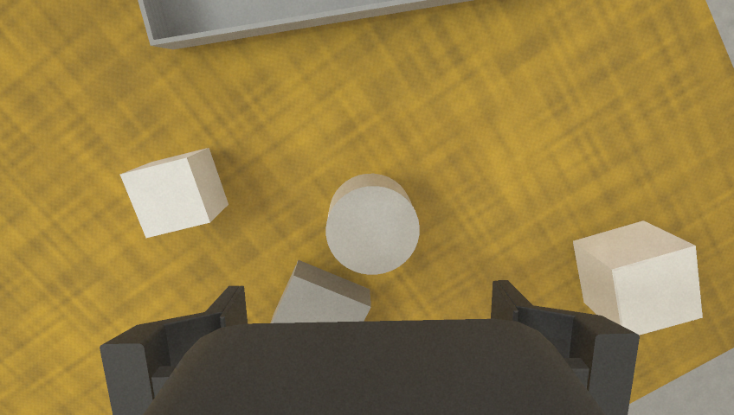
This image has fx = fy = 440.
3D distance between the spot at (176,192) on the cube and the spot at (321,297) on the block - 88 millimeters
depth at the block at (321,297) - 228 millimeters
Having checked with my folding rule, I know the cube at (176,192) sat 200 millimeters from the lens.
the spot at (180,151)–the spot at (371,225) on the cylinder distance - 107 millimeters
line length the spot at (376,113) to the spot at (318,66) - 37 millimeters
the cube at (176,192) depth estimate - 200 millimeters
